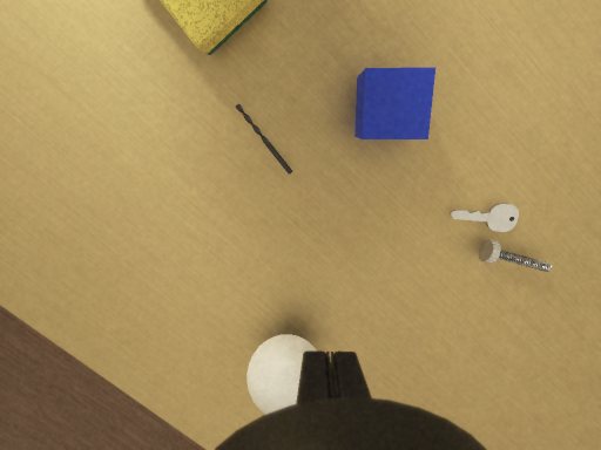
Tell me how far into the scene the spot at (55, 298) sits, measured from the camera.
Maybe 0.311 m.
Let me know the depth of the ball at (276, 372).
0.256 m.
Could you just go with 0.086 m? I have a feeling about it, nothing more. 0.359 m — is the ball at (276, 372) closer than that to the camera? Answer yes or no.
yes
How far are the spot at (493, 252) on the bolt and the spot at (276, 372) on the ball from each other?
I'd say 0.193 m.
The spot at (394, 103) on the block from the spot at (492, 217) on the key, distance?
That's roughly 0.132 m.
